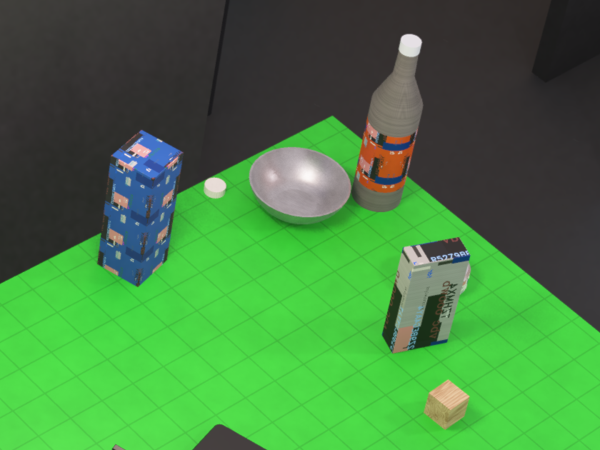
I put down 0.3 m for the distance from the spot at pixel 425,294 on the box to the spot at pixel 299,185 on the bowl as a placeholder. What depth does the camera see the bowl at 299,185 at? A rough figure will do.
approx. 3.7 m
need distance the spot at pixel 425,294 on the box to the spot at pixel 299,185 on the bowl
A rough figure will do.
approx. 0.4 m
